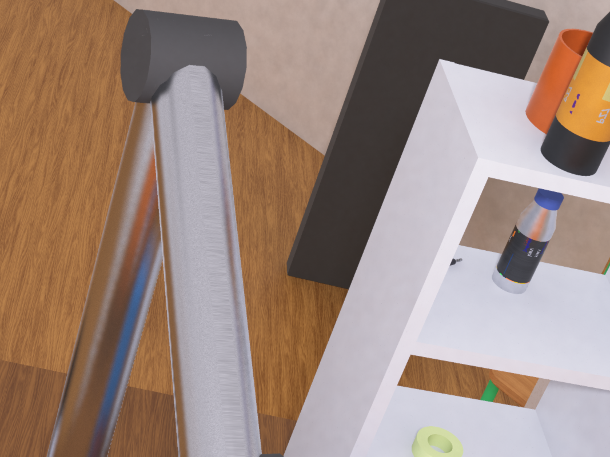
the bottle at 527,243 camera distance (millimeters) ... 1447
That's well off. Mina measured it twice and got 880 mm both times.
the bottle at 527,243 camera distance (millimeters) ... 880
